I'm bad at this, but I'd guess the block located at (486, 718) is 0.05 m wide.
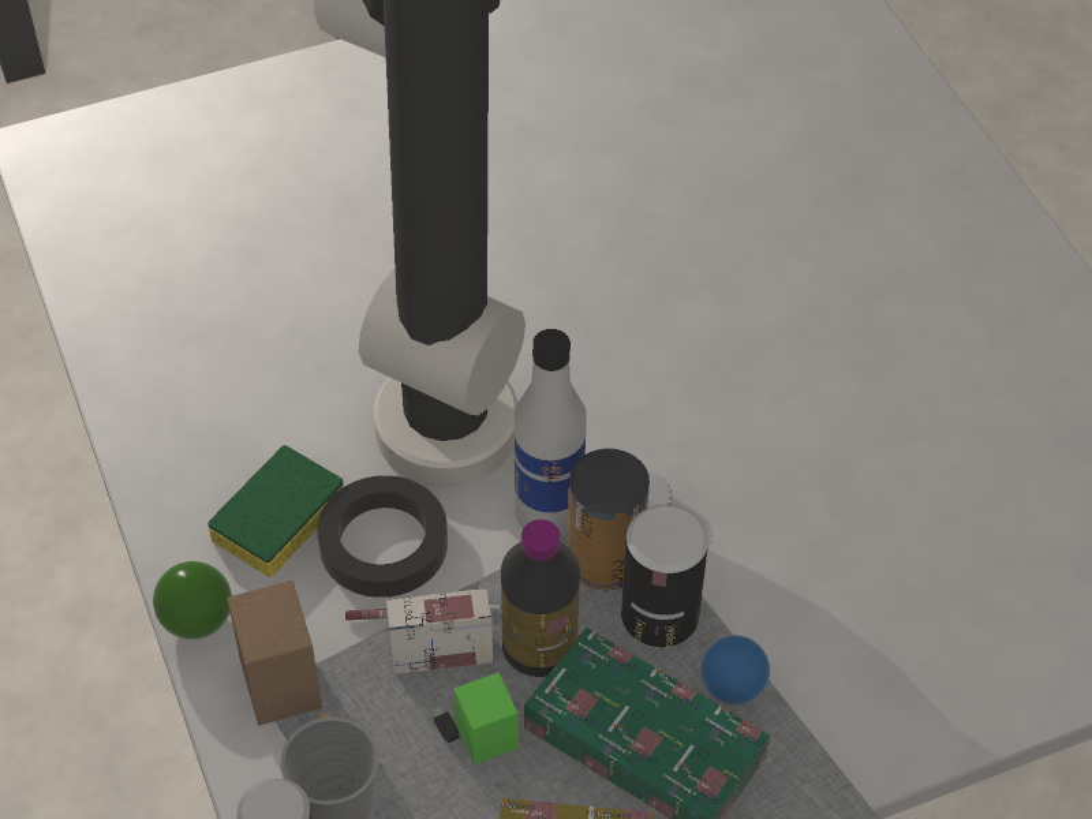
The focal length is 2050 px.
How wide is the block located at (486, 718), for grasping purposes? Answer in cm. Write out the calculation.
Distance from the camera ≈ 162.3 cm
Opposite edges: (459, 728), (515, 707)
Span in the image = sqrt((515 - 459)^2 + (728 - 707)^2) = 60 px
Physical span = distance from the camera * span in the image / focal length = 162.3 * 60 / 2050 = 4.8 cm
